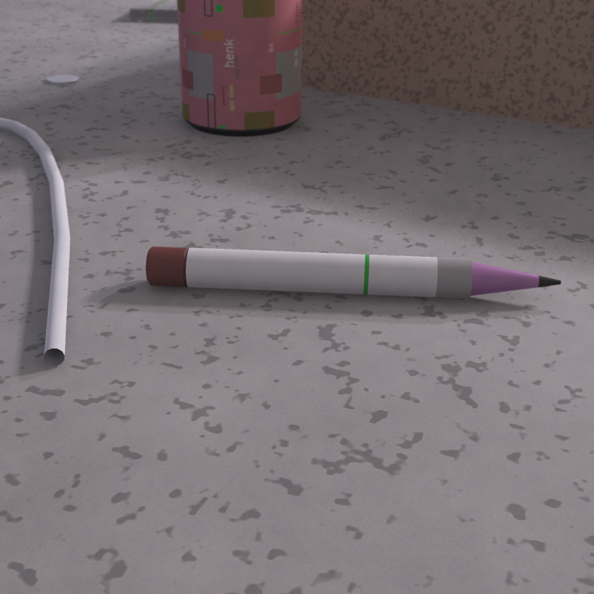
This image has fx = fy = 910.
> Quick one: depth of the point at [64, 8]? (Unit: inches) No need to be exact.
34
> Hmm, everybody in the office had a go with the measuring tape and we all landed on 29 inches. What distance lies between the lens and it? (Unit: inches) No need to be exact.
29
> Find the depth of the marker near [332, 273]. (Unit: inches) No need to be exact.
10
